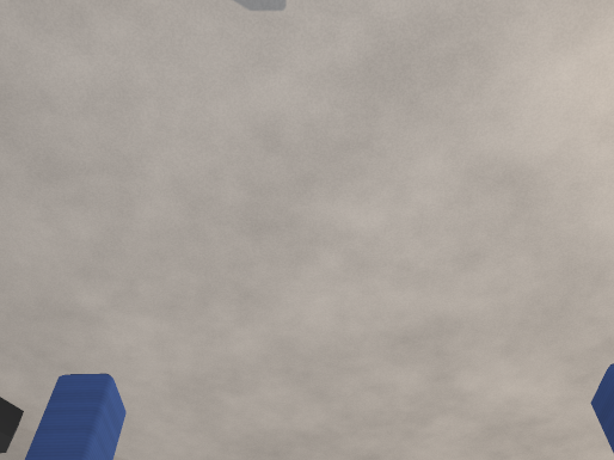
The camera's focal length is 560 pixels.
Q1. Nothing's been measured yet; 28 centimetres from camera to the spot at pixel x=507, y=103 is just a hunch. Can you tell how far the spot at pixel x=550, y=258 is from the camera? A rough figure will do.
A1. The camera is 25 centimetres from the spot at pixel x=550, y=258.

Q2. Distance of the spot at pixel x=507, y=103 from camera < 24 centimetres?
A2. yes

